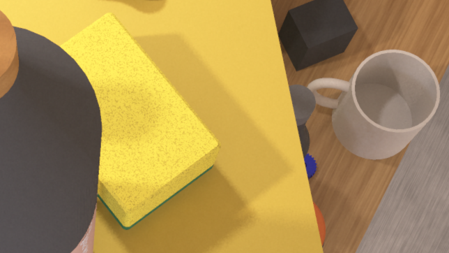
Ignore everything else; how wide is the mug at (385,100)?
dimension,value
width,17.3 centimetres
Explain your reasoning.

Real span: about 17.3 cm (your figure)
So the width is 17.3 cm.
